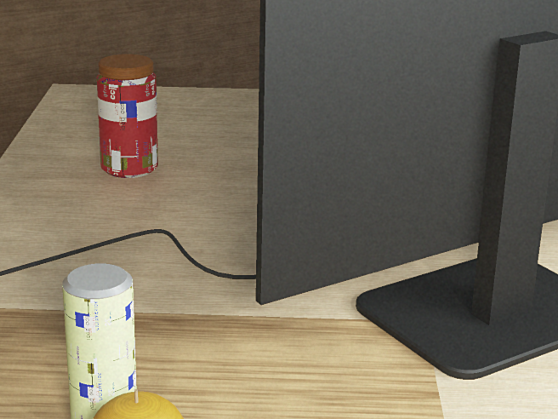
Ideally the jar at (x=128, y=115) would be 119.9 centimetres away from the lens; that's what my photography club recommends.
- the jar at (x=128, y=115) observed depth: 131.6 centimetres
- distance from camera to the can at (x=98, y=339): 81.1 centimetres
